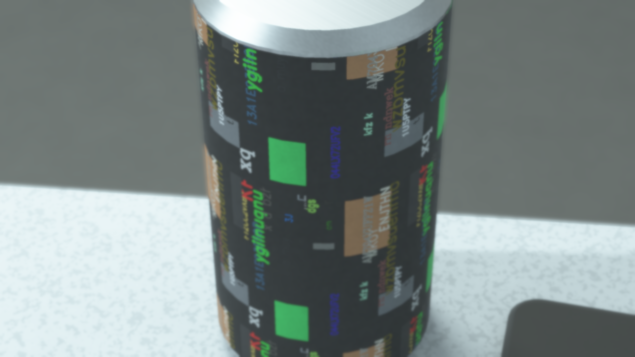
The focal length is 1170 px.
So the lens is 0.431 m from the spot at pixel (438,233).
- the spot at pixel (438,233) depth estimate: 0.431 m
